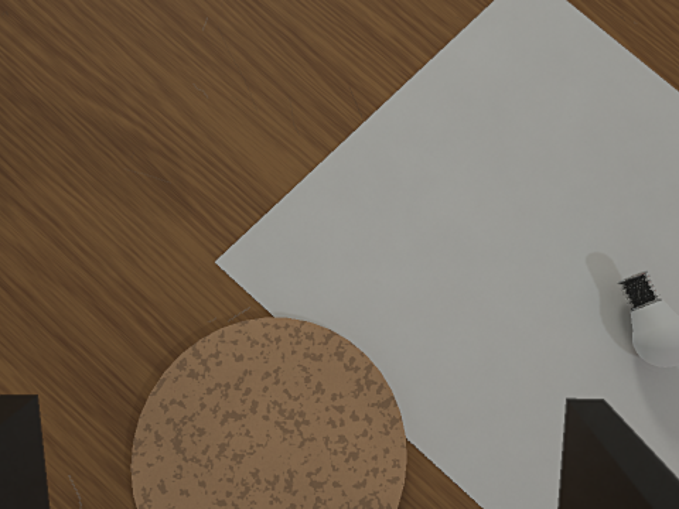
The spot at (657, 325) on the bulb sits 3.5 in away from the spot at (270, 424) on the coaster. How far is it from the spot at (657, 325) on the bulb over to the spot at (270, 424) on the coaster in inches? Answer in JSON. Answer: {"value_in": 3.5}
